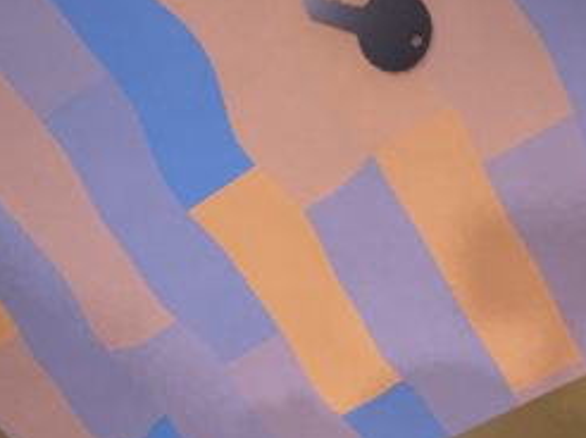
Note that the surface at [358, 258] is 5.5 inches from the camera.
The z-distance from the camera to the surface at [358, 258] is 5.5 inches.
